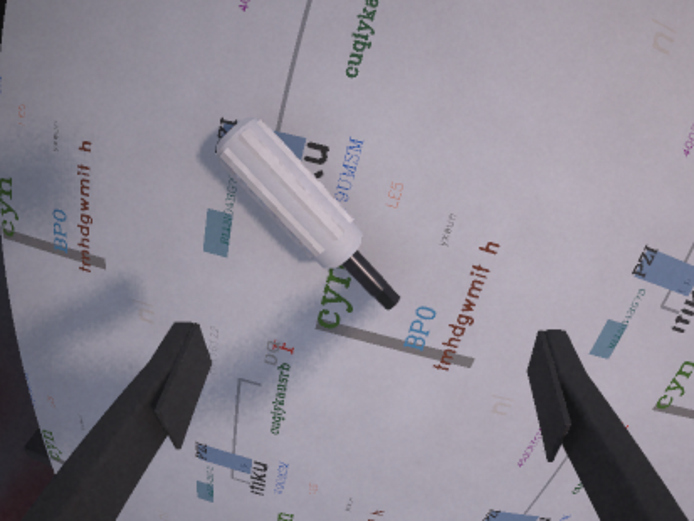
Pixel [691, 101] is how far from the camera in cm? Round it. 17 centimetres.
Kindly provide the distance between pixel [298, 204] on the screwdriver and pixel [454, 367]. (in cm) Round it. 12 centimetres.
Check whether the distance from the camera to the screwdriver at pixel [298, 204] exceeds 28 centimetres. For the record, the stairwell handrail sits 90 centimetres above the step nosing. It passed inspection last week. No.
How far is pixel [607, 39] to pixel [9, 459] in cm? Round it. 219 centimetres.
